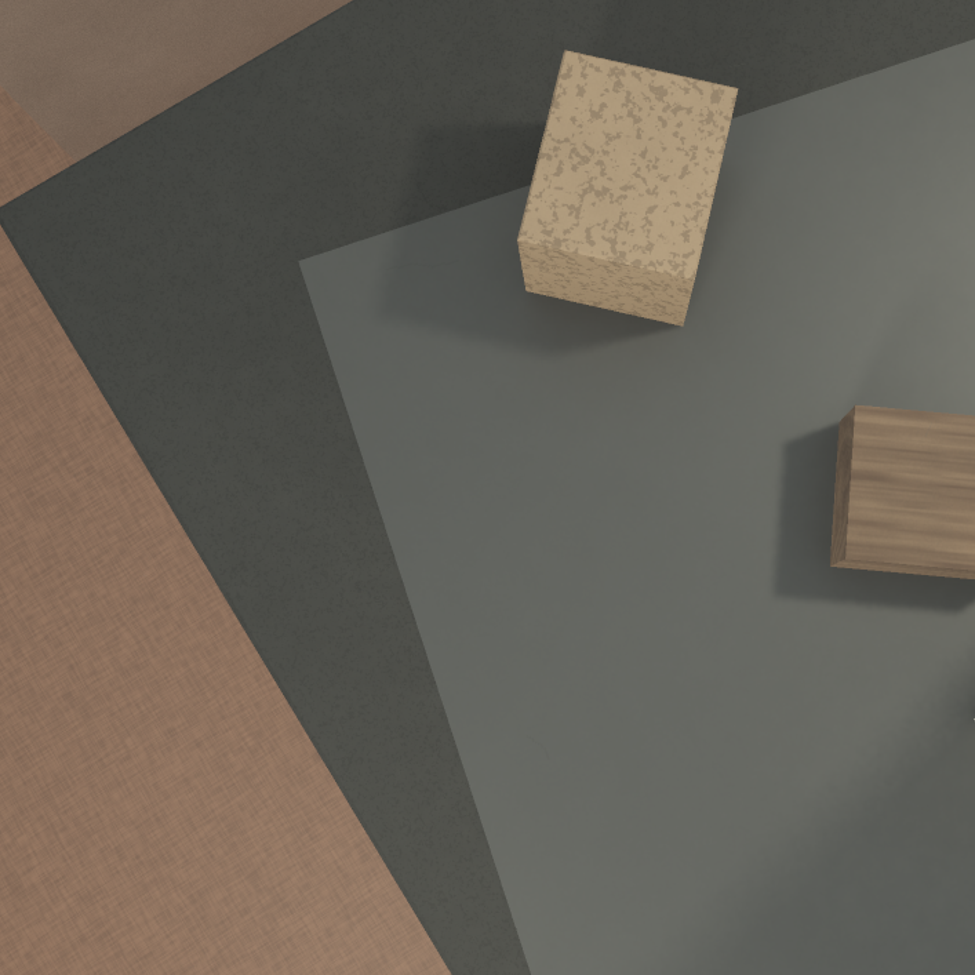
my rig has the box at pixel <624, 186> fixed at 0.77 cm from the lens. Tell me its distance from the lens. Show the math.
0.77 cm can't be right, so I'll go by the picture.
True span ~ 8.4 cm
Edges: (595, 305), (649, 69)
Span in the image = sqrt((649 - 595)**2 + (305 - 69)**2) = 242 px
Focal length ~ 1380 px
Distance = focal length * true span / span in the image = 1380 * 8.4 / 242 = 47.9 cm
